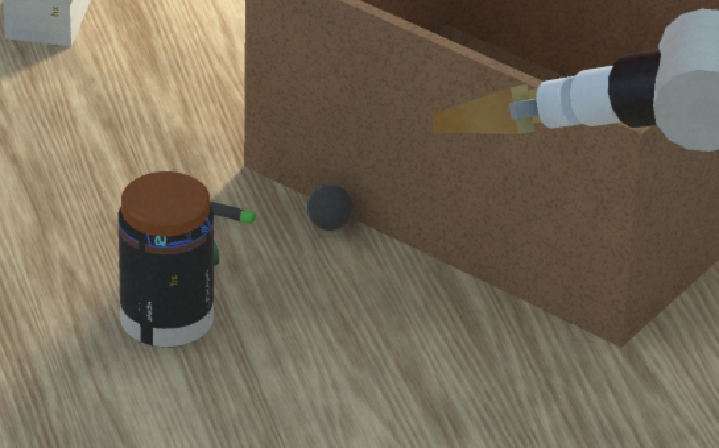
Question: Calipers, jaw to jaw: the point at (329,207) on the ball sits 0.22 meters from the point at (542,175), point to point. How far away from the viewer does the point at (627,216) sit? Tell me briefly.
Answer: The point at (627,216) sits 2.76 meters from the camera.

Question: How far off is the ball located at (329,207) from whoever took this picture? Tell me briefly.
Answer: The ball located at (329,207) is at a depth of 2.93 meters.

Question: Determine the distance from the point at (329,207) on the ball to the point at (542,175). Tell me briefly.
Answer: The point at (329,207) on the ball and the point at (542,175) are 0.22 meters apart.

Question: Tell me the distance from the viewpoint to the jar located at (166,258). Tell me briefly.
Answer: Seen from the camera, the jar located at (166,258) lies at a depth of 2.76 meters.

